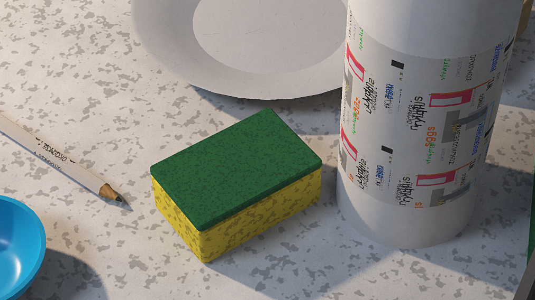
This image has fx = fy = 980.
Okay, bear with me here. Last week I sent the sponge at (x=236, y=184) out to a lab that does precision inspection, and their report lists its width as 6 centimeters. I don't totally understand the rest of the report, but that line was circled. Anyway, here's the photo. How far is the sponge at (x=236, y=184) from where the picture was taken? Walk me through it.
Physical span ≈ 6.0 cm (your figure)
Endpoints: (212, 135), (265, 230)
Span in pixels = √((265 − 212)² + (230 − 135)²) = 109 px
Depth = focal length × physical span ÷ span in pixels = 980 × 6.0 ÷ 109 = 53.9 cm
